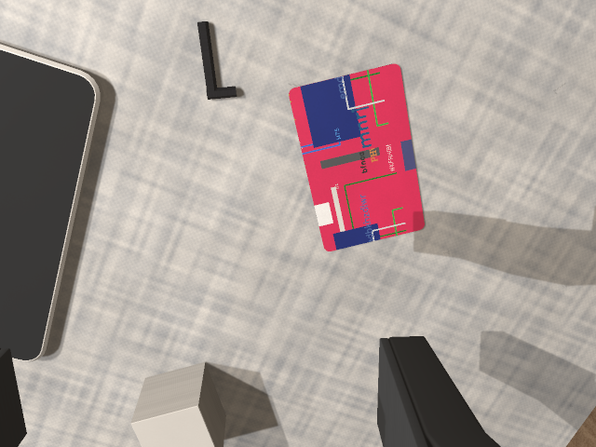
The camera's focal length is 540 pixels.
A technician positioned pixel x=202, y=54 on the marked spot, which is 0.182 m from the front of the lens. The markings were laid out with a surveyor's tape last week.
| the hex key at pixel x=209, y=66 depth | 0.183 m |
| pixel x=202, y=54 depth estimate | 0.182 m |
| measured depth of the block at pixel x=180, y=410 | 0.201 m |
